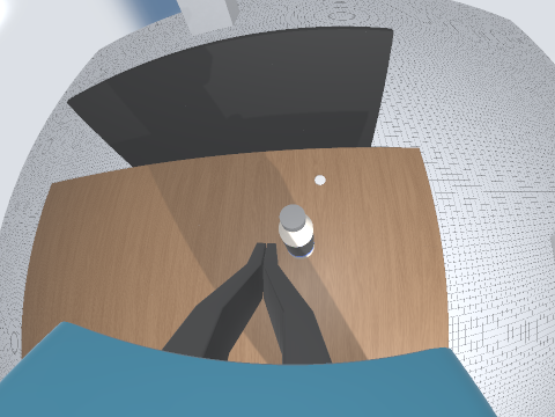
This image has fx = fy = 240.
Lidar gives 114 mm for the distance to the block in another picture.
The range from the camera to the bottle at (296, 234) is 292 mm.
